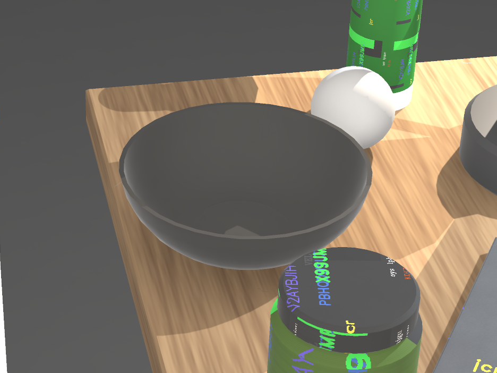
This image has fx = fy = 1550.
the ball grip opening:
5.5 centimetres
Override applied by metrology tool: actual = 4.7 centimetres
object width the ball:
4.7 centimetres
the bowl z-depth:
85.8 centimetres
